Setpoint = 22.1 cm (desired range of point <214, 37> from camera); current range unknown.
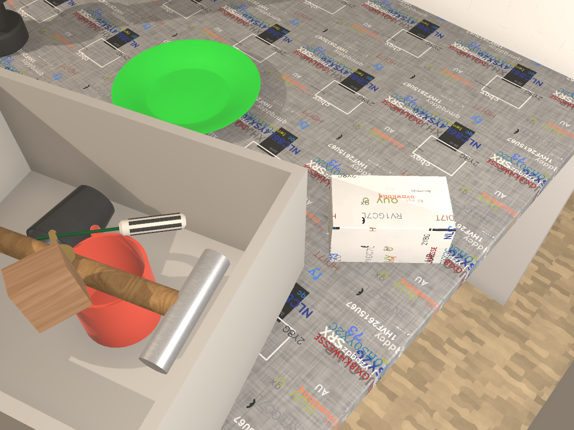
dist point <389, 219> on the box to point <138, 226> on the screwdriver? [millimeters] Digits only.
267
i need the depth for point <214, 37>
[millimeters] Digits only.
956
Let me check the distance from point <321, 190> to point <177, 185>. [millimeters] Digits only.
197
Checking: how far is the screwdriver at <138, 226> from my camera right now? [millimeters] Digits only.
595
